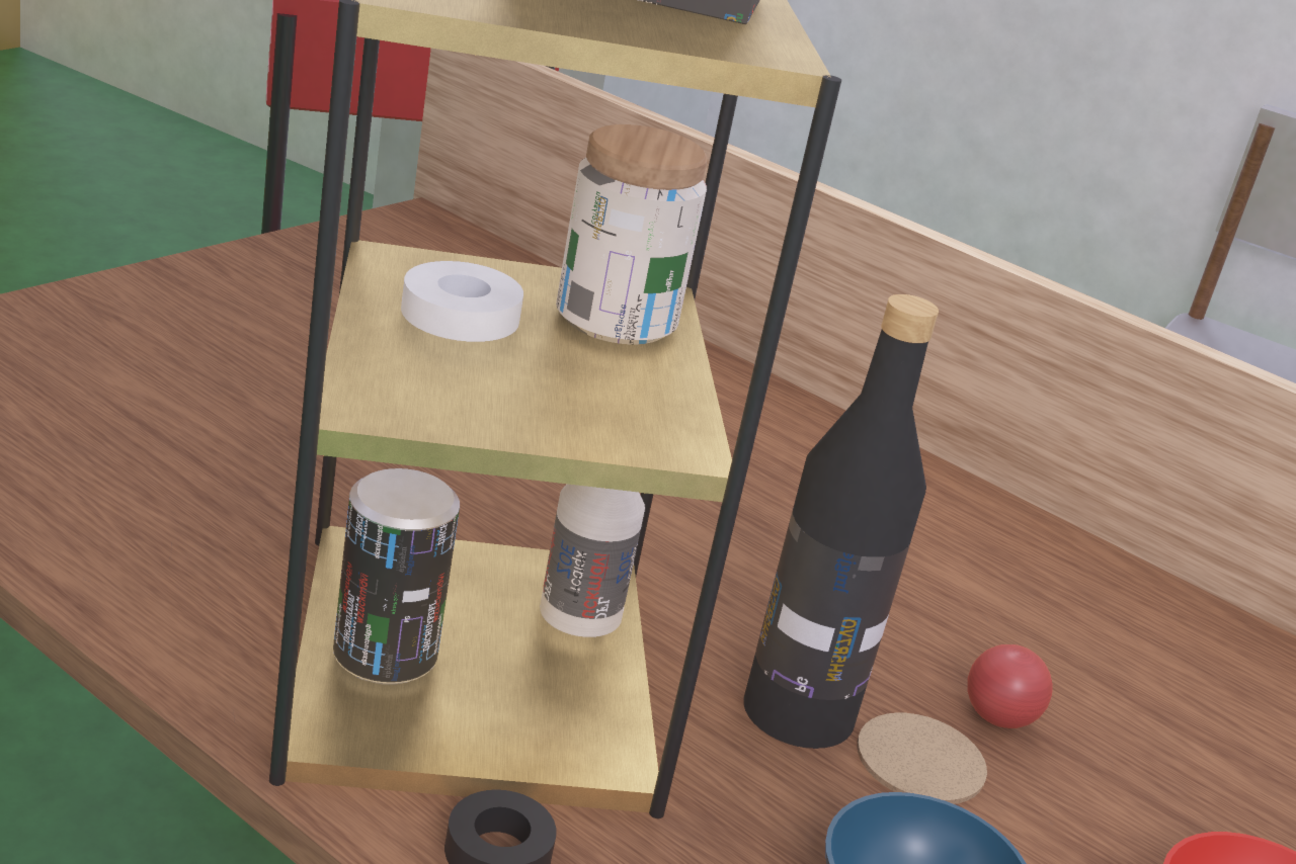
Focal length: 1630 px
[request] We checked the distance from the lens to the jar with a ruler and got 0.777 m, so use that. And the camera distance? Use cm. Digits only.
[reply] 77.7
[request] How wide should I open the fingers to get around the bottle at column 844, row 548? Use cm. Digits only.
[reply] 6.1
